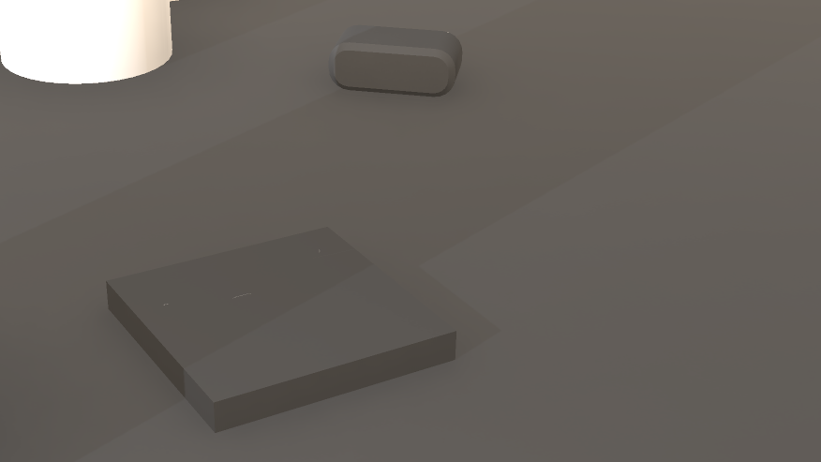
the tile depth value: 34 cm
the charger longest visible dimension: 4 cm
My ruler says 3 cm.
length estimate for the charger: 3 cm
